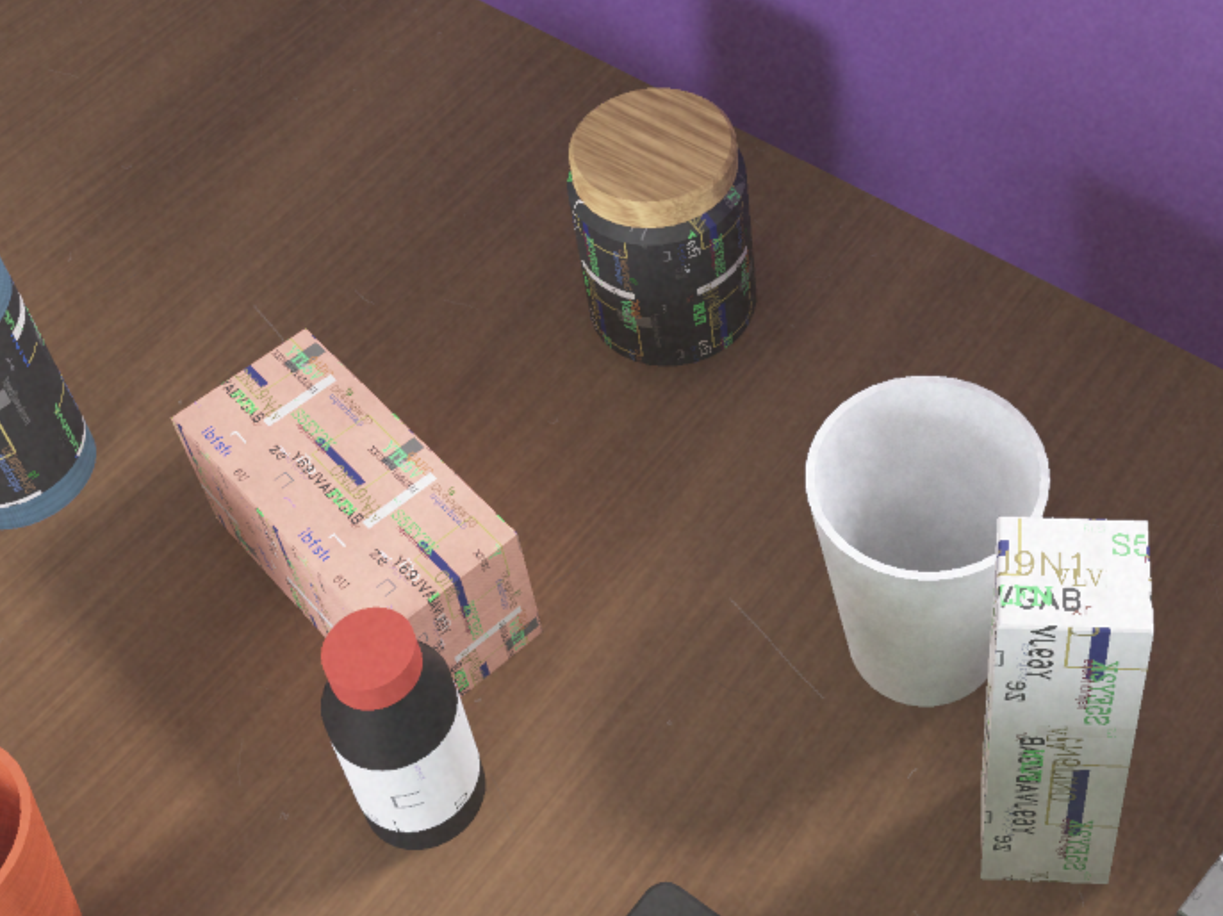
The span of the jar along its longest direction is 116 mm.
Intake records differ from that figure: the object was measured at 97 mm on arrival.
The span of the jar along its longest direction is 97 mm.
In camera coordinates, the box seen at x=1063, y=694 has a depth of 491 mm.
